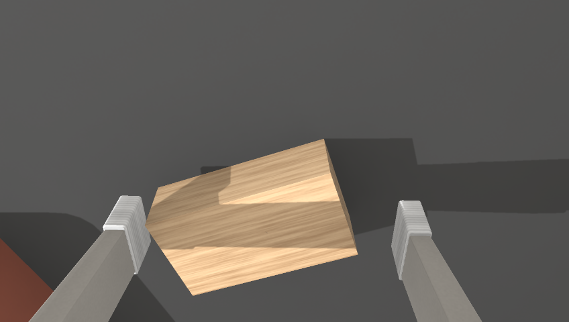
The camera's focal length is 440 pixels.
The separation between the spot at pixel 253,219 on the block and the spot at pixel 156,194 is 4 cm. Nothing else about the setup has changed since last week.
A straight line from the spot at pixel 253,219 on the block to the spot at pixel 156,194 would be 4 cm long.
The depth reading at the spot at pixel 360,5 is 13 cm.
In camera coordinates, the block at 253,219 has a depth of 15 cm.
